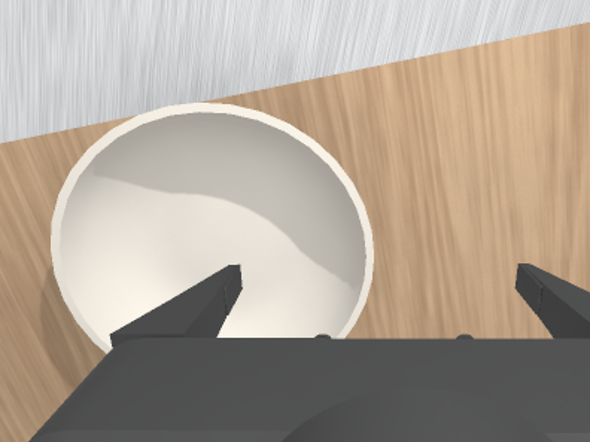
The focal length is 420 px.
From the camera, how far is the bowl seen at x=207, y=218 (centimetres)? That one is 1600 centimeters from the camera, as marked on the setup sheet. It looks closer to 17.8 centimeters, so I'd double-check that 1600 centimeters.
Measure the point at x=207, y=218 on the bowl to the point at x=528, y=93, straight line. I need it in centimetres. 14.1 centimeters.
